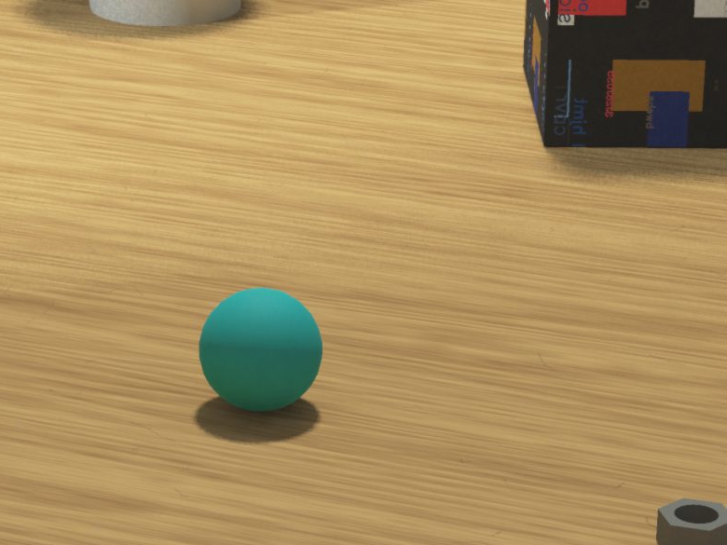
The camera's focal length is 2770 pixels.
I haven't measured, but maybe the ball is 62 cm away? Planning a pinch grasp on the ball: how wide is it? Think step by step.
Depth ≈ 72.5 cm
Edges: (217, 393), (303, 306)
Size in the image = sqrt((303 - 217)^2 + (393 - 306)^2) = 122 px
True size = depth * size in the image / focal length = 72.5 * 122 / 2770 = 3.2 cm
